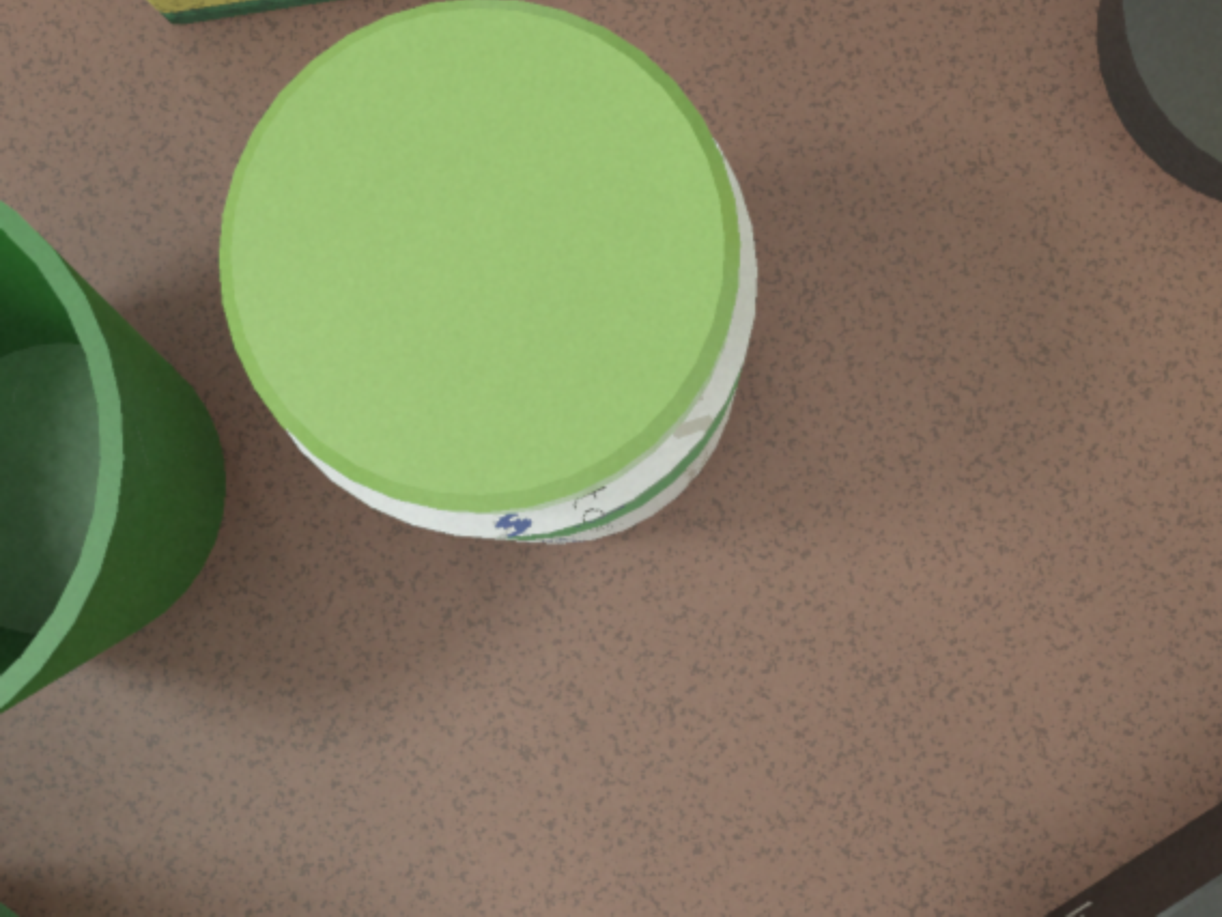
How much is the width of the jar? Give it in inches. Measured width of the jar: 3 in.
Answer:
3 in
